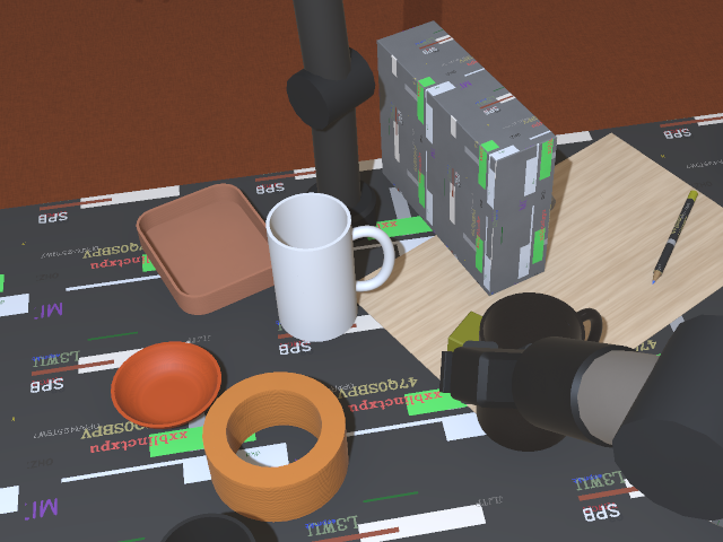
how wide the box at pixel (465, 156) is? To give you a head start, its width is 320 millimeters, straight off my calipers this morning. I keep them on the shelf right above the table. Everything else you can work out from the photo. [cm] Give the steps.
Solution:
True size = 32.0 cm (as stated)
There's nothing to calculate: the width is 32.0 cm.
